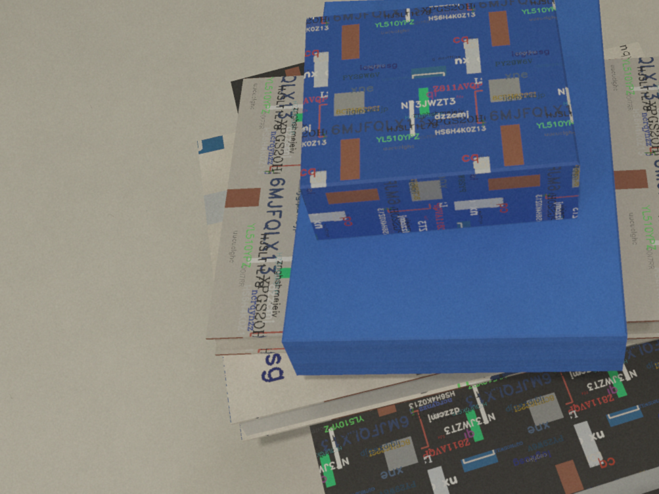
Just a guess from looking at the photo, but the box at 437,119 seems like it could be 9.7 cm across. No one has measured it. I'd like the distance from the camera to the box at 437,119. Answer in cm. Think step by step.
Real size ≈ 8.6 cm
Endpoints: (302, 129), (570, 106)
Apparent size = sqrt((570 - 302)^2 + (129 - 106)^2) = 269 px
Focal length ≈ 1020 px
Distance from the camera = focal length * real size / apparent size = 1020 * 8.6 / 269 = 32.6 cm
